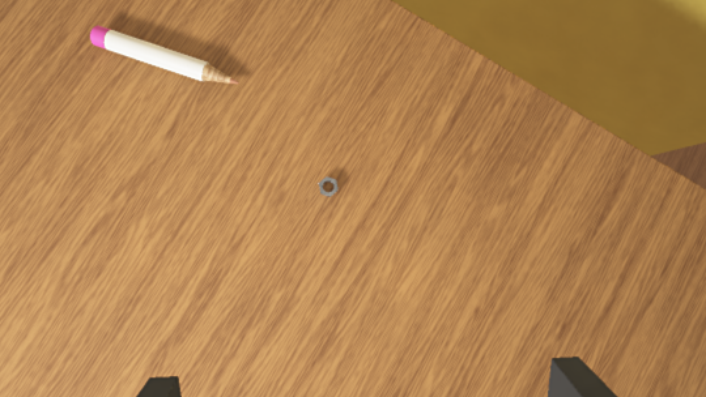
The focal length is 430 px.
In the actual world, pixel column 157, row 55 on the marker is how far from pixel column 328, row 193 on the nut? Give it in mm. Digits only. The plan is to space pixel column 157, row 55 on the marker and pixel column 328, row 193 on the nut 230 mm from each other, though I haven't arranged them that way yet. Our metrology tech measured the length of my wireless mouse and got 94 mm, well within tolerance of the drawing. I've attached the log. 194
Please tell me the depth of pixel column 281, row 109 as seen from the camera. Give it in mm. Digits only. 400
